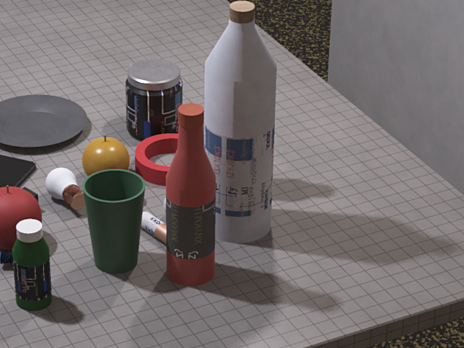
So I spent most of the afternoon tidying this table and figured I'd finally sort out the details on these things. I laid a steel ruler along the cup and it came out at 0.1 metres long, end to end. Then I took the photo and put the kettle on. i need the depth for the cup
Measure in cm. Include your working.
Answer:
True size = 10.0 cm (given)
Edges: (111, 169), (127, 271)
Size in the image = √((127 − 111)² + (271 − 169)²) = 103 px
Focal length ≈ 1530 px
Distance from the camera = focal length × true size ÷ size in the image = 1530 × 10.0 ÷ 103 = 148.5 cm
